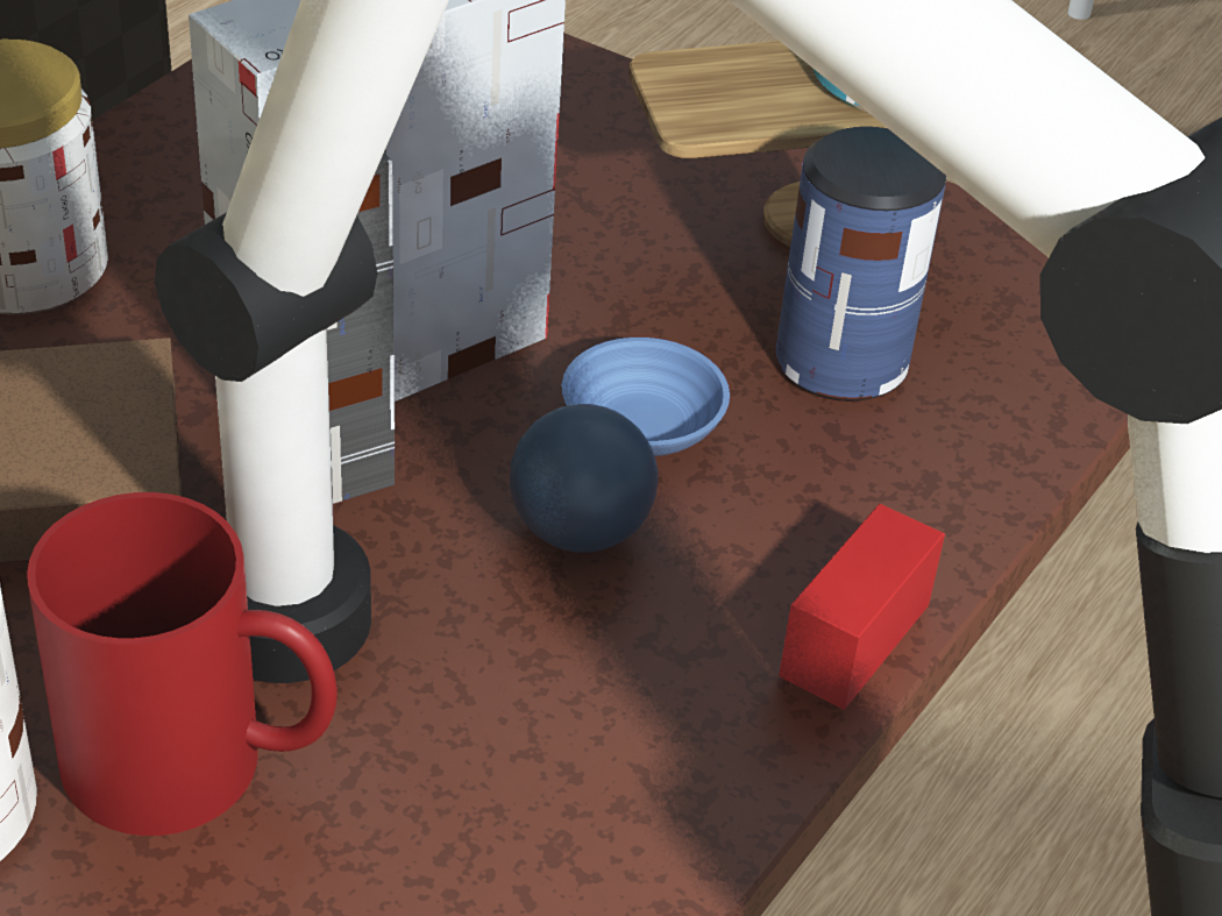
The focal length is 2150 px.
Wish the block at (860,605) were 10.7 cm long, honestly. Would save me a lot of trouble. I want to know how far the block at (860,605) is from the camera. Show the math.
True size: about 9.0 cm
Edges: (795, 684), (924, 524)
Size in pixels = sqrt((924 - 795)^2 + (684 - 524)^2) = 206 px
Distance = focal length * true size / size in pixels = 2150 * 9.0 / 206 = 93.9 cm
